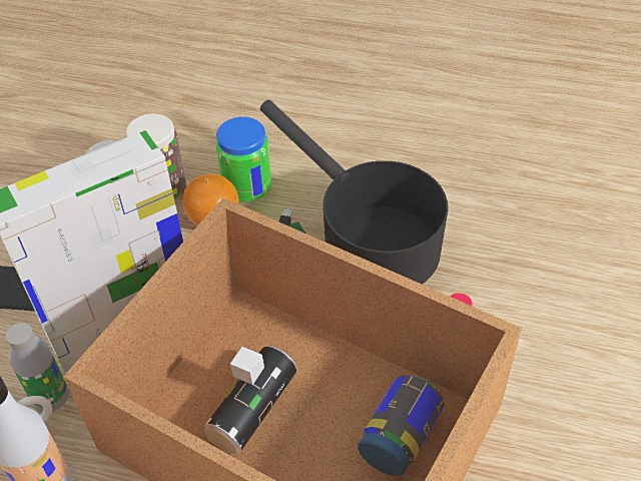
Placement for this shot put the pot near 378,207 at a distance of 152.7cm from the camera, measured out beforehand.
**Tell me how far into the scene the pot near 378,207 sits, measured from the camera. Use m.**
1.527 meters.

